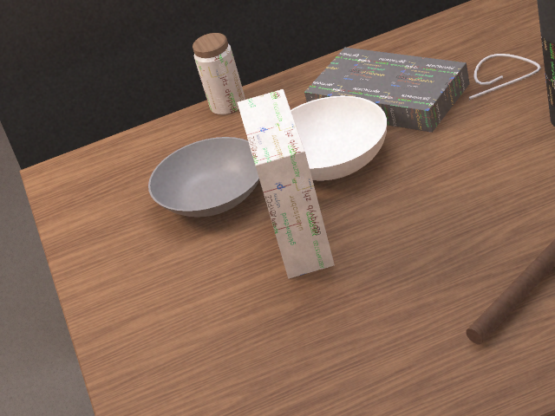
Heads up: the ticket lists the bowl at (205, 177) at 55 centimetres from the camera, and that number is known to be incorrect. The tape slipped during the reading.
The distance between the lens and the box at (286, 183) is 167 centimetres.
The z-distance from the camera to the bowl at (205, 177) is 199 centimetres.
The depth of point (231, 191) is 195 centimetres.
